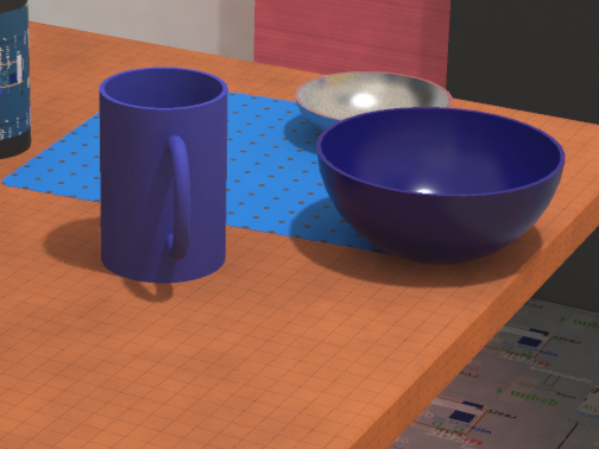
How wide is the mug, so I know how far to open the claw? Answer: Somewhere near 0.08m.
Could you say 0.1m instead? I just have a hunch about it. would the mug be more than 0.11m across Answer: No
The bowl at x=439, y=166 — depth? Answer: I'd say 1.37m.
